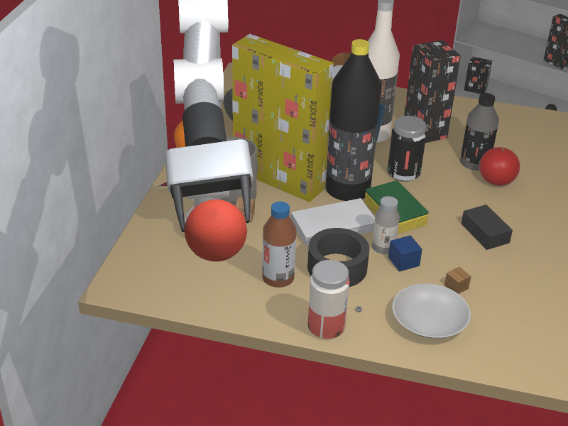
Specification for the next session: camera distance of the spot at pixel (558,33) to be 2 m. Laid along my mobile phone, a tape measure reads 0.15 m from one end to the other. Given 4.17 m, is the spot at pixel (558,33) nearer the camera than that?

yes

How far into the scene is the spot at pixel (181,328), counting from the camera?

1.49 m

